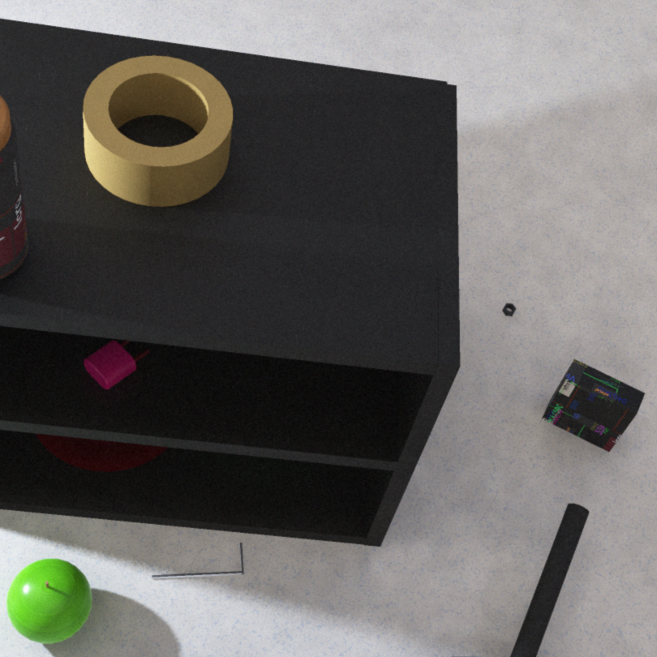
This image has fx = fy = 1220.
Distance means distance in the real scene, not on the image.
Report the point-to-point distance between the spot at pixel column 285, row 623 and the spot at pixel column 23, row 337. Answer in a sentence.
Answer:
From the spot at pixel column 285, row 623 to the spot at pixel column 23, row 337 it is 0.356 meters.
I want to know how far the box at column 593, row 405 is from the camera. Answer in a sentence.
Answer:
The z-distance from the camera to the box at column 593, row 405 is 1.234 meters.
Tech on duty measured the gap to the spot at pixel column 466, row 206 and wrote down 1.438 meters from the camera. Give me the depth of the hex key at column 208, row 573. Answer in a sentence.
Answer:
Along the camera's viewing axis, the hex key at column 208, row 573 is 1.146 meters out.
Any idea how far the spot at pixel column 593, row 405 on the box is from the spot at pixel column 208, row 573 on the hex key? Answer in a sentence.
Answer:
Measured point to point, the spot at pixel column 593, row 405 on the box and the spot at pixel column 208, row 573 on the hex key are 0.42 meters apart.
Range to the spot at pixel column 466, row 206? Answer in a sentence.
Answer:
The distance from the camera to the spot at pixel column 466, row 206 is 1.438 meters.
